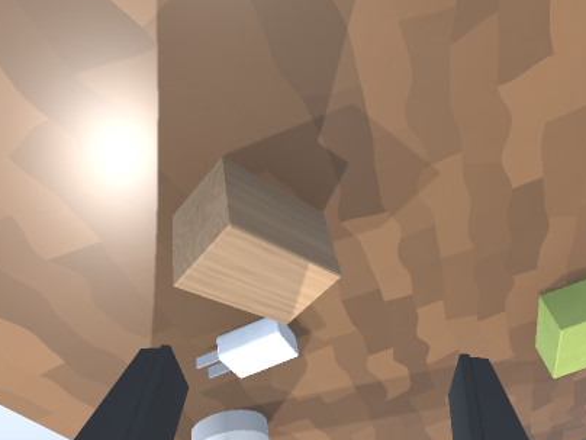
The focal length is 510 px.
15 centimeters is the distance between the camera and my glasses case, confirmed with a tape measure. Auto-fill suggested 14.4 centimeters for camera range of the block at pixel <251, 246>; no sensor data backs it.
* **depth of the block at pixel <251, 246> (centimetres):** 18.5
